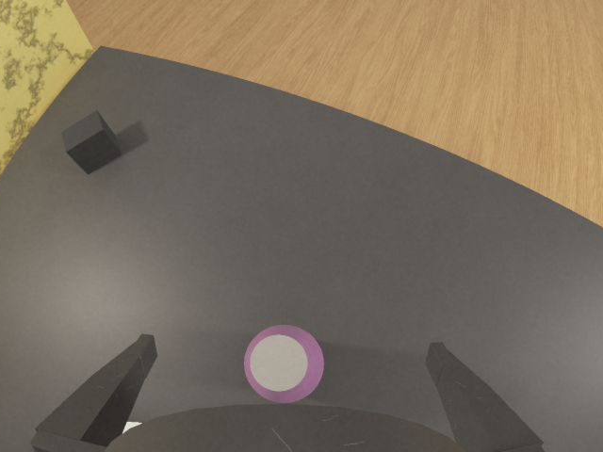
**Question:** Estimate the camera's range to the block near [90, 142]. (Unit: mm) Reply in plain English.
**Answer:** Its depth is about 359mm.

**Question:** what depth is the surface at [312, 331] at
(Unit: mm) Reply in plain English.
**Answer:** About 328mm from the camera.

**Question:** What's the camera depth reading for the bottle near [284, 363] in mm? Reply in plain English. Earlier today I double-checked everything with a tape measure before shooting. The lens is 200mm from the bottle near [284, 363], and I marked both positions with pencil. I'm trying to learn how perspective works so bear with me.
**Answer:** It's 200mm away.

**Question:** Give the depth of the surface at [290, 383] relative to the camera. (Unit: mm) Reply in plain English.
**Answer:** It's 196mm away.

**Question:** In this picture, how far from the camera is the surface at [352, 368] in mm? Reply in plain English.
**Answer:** 341mm.

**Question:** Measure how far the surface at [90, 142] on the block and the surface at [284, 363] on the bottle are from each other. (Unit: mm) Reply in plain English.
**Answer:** I get 352mm.

